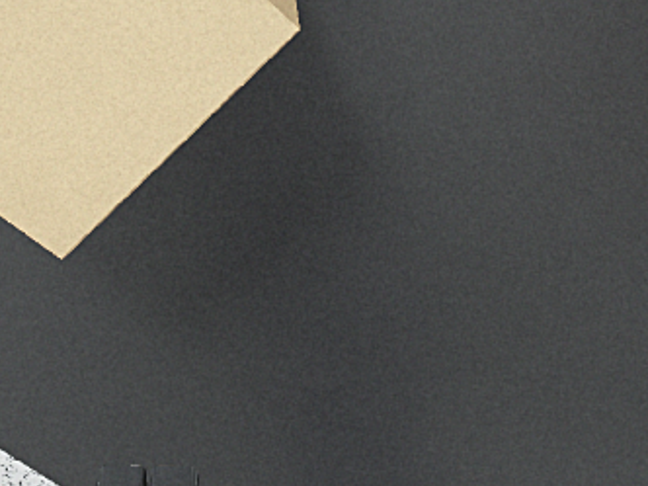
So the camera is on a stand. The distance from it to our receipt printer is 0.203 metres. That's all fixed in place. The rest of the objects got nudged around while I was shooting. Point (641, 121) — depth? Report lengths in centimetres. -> 28.5
